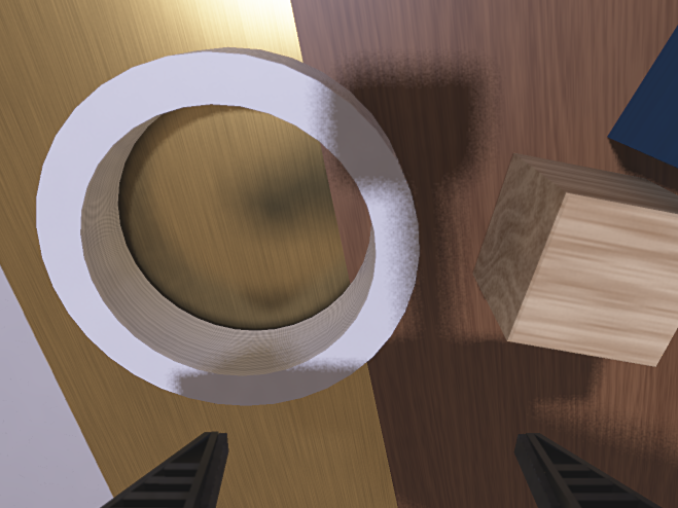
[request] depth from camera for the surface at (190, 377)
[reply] 0.148m
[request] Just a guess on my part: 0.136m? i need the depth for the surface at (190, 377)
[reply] 0.148m
